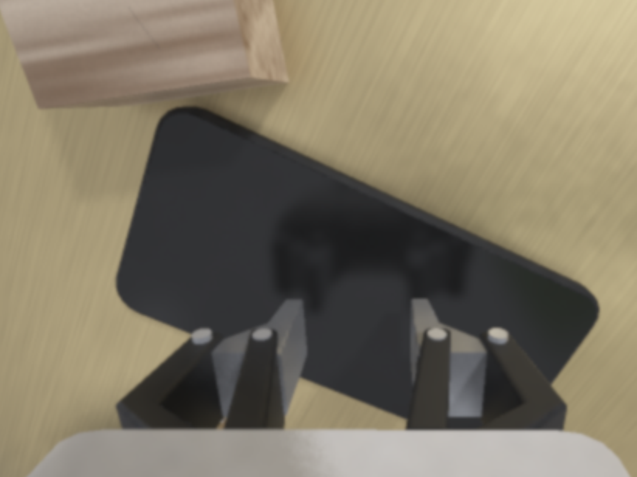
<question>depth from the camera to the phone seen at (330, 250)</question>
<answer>Approximately 14 centimetres.</answer>
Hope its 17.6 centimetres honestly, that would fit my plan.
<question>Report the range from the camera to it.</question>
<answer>Looks like 14 centimetres.</answer>
